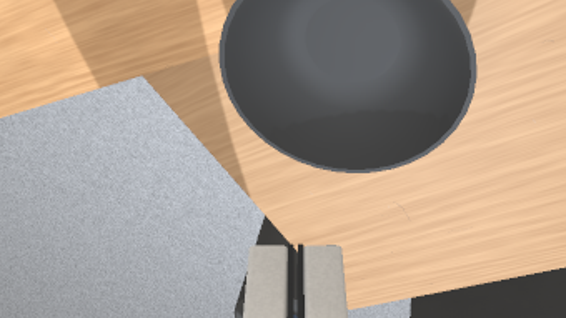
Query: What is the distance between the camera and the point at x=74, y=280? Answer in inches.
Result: Approximately 77.6 inches
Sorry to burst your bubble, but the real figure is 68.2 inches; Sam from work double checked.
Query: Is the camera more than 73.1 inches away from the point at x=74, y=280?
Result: No
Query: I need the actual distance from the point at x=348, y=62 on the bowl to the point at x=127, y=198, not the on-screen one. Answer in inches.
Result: Approximately 47.2 inches
